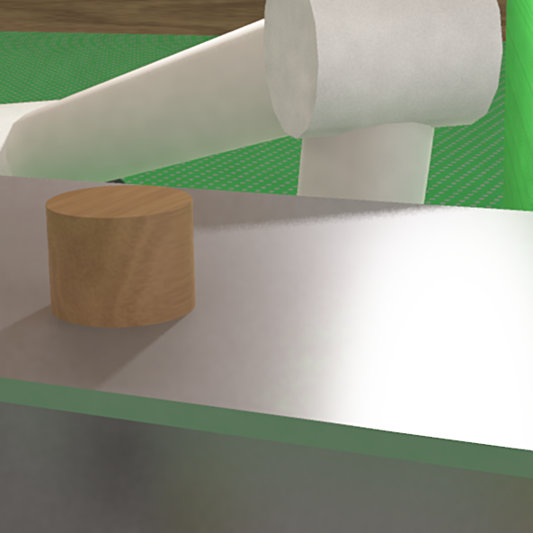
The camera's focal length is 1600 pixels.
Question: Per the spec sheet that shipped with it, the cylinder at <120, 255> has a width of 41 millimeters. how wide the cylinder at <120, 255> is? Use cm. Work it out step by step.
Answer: Actual size ≈ 4.1 cm (as stated)
There's nothing to calculate: the width is 4.1 cm.
